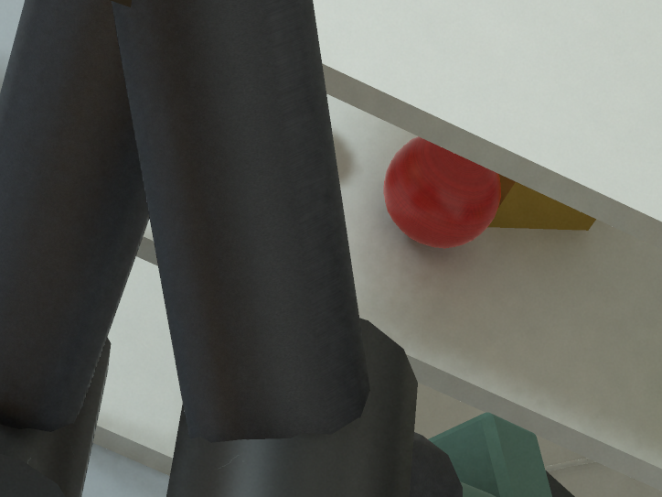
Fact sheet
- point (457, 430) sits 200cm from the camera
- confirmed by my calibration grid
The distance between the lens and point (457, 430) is 200cm.
